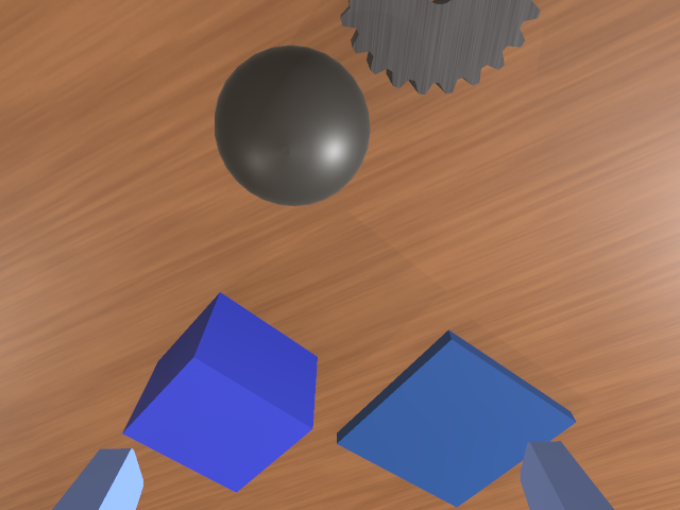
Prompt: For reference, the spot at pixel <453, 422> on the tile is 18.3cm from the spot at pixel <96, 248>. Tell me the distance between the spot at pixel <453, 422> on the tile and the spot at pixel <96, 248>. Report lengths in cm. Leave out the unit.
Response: 18.3

